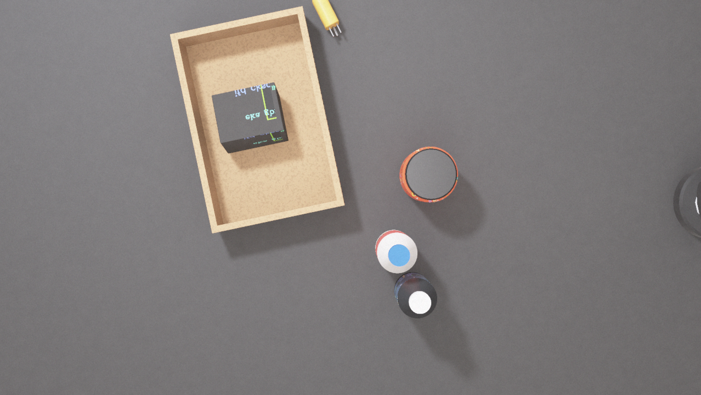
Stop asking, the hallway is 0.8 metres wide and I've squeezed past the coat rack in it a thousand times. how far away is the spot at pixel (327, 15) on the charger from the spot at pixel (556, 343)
around 0.62 metres
